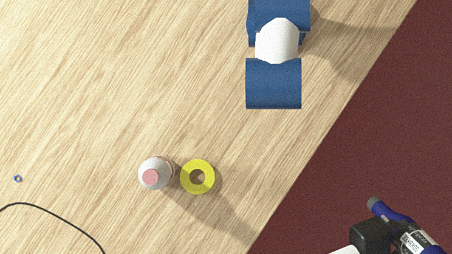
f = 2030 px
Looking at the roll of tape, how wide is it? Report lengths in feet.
0.2
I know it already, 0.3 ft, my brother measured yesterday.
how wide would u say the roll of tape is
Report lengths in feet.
0.3
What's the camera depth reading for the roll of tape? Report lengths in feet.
17.6
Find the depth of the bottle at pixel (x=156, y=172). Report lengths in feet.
16.7
